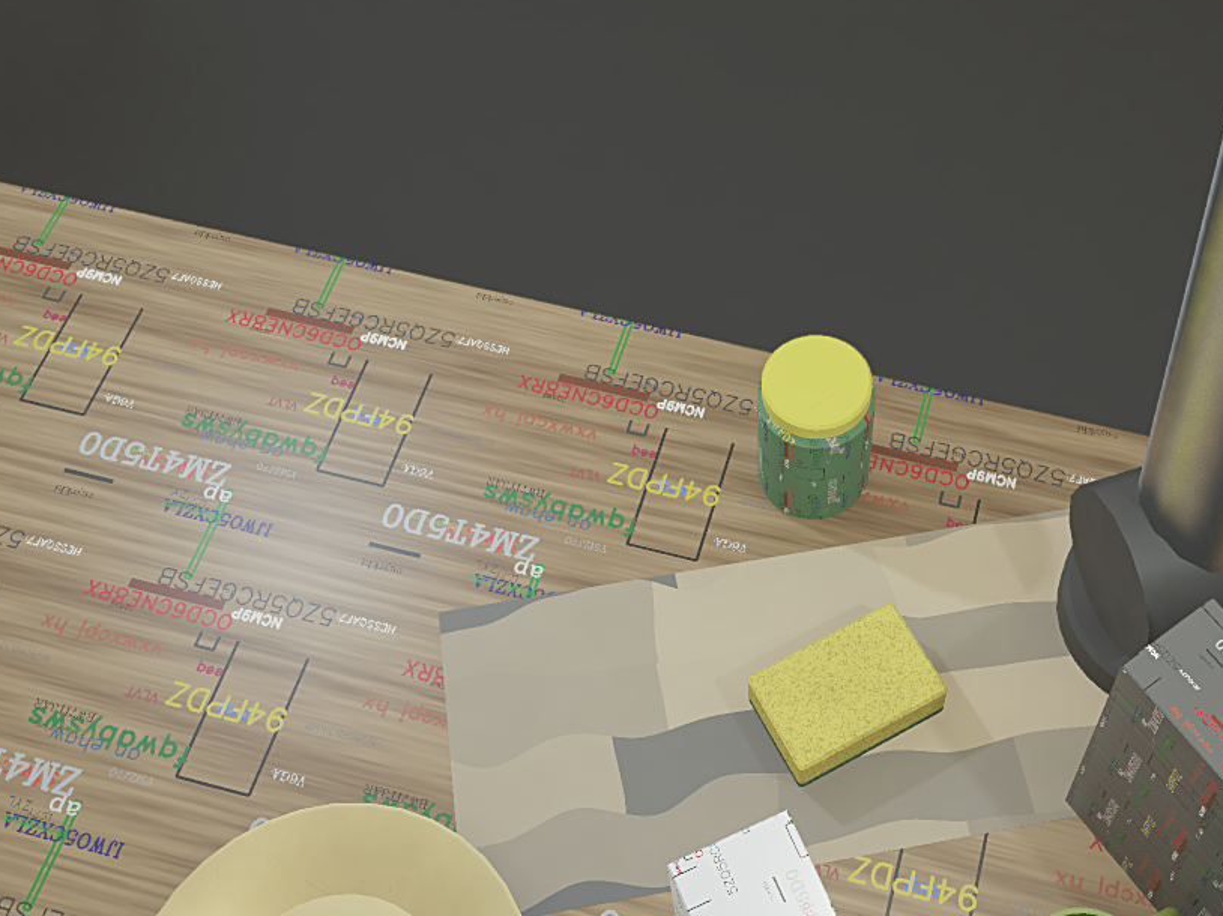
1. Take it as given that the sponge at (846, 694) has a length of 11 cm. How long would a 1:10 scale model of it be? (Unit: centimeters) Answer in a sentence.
Going by the figure you gave, it's 1.1 cm.
